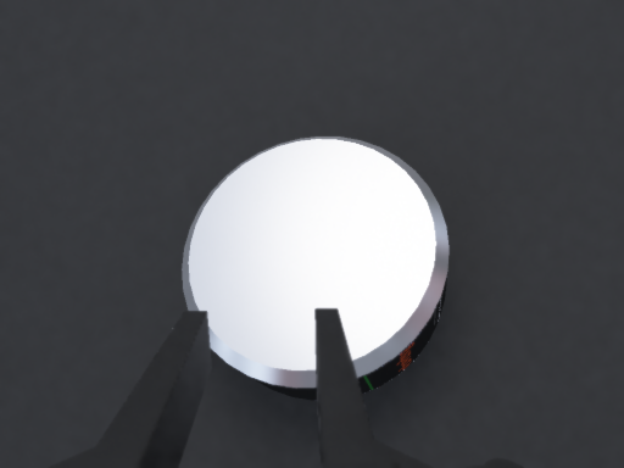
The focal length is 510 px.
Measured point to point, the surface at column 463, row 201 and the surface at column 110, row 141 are 16.1 cm apart.
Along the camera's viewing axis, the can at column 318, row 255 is 15.6 cm out.
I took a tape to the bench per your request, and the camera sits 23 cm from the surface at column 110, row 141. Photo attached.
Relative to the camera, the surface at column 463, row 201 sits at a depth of 18.4 cm.
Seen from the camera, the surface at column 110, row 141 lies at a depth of 23 cm.
